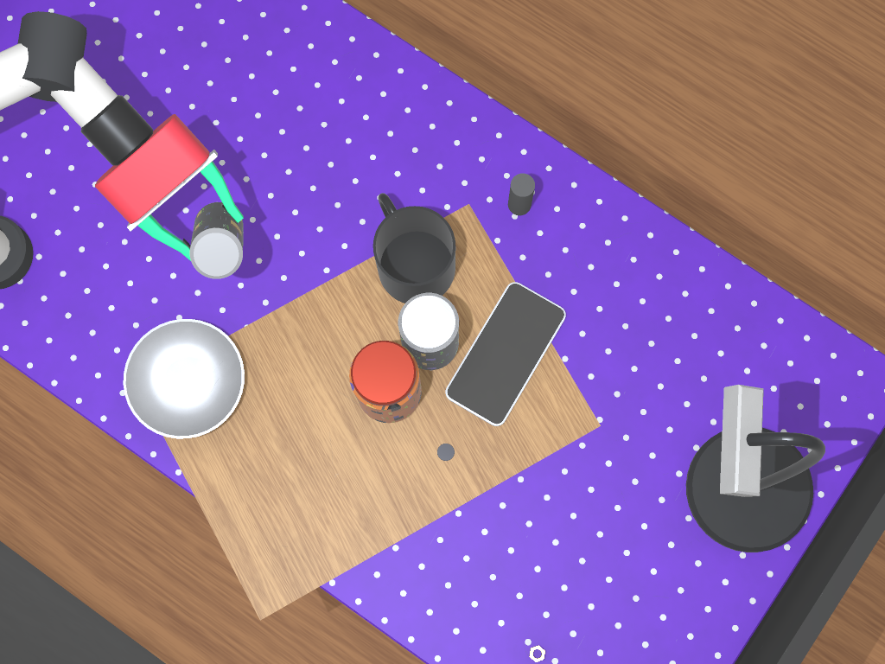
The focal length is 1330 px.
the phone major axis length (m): 0.16
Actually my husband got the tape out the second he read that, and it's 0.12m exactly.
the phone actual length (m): 0.12
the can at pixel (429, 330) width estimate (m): 0.05
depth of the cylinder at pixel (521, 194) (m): 1.14
